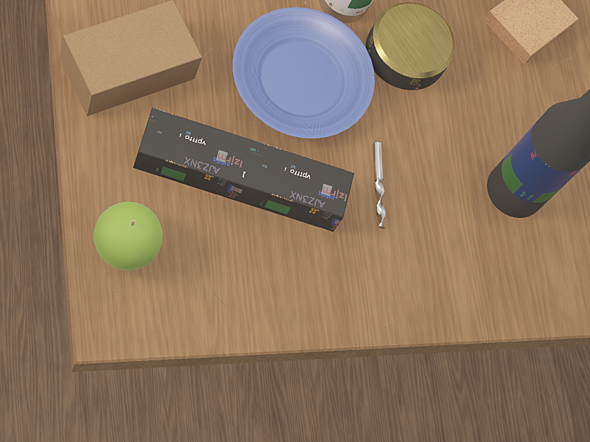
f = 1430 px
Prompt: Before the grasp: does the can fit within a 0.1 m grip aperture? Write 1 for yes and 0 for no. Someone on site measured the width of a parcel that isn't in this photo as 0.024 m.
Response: 1

